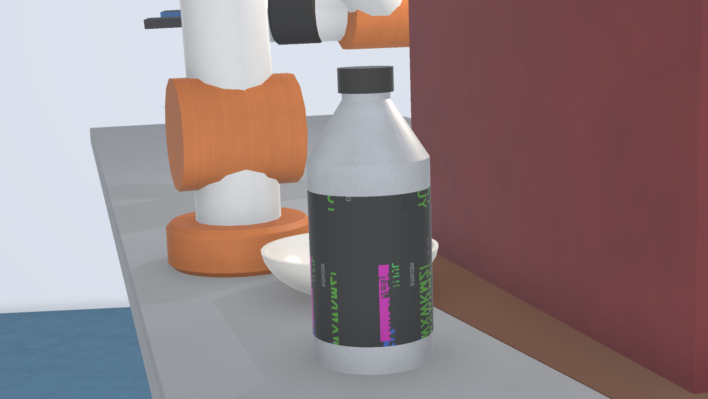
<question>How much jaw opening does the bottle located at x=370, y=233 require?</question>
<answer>6.5 cm</answer>
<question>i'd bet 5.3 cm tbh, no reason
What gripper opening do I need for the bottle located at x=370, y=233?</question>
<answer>6.5 cm</answer>
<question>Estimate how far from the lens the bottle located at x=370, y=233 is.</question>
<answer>55.2 cm</answer>
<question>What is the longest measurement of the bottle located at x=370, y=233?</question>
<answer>16.1 cm</answer>
